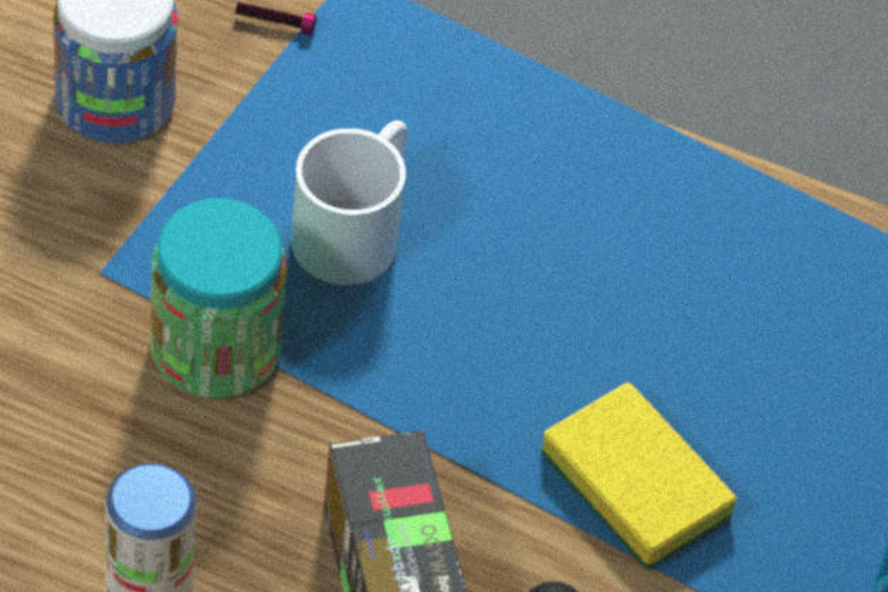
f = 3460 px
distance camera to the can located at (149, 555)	203 centimeters
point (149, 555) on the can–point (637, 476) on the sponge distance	34 centimeters
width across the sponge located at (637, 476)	8 centimeters
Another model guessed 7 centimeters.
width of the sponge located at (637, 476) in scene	8 centimeters
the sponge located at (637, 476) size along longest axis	11 centimeters
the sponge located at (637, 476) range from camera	218 centimeters
